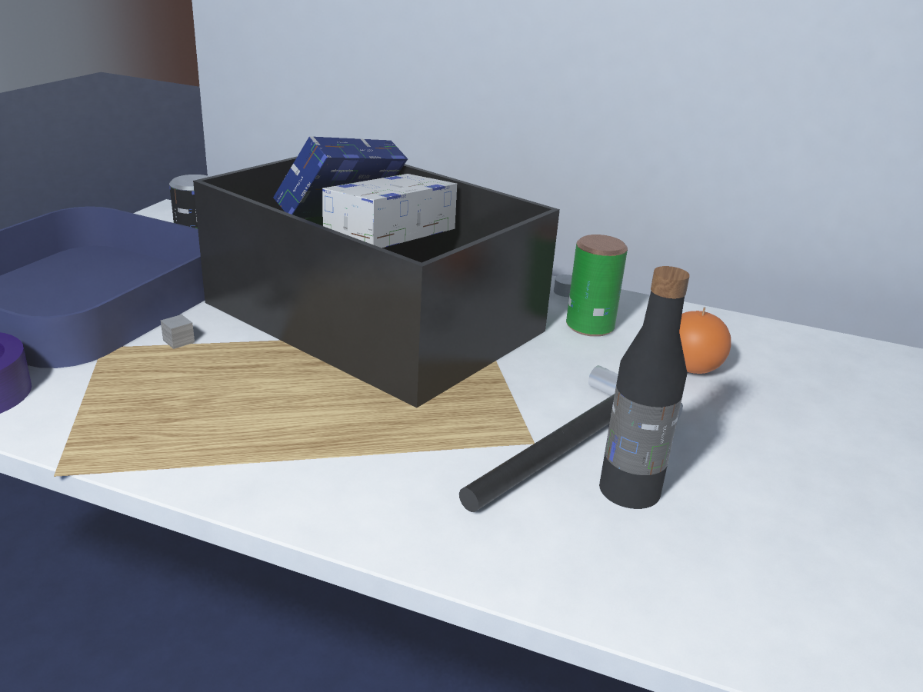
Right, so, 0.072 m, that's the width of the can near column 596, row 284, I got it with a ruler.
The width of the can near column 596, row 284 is 0.072 m.
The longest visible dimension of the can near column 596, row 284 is 0.148 m.
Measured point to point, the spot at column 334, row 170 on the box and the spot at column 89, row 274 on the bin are 0.459 m apart.
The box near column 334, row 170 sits 1.158 m from the camera.
